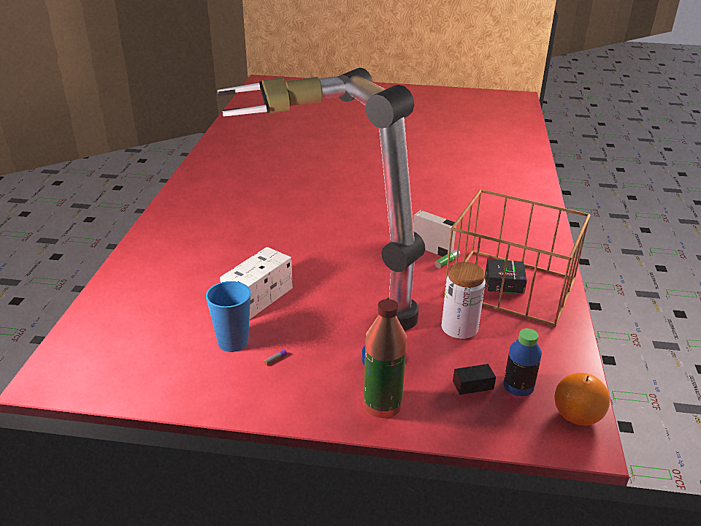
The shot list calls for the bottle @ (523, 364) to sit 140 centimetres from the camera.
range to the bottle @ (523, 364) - 114 centimetres
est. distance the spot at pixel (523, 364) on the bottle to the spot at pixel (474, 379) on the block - 8 centimetres
